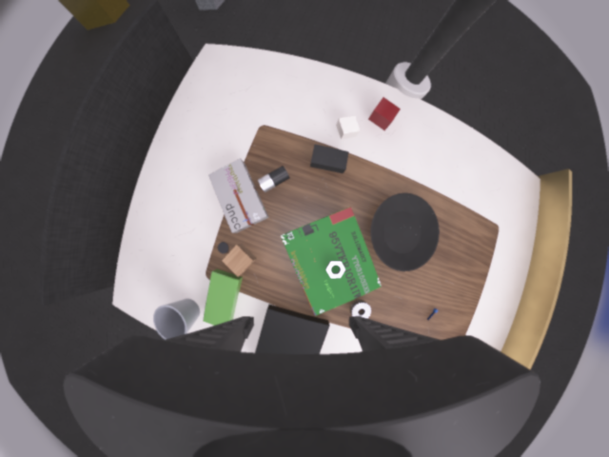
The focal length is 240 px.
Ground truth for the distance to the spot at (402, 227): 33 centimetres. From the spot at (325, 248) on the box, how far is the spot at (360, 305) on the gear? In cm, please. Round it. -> 10 centimetres
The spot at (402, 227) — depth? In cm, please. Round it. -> 33 centimetres
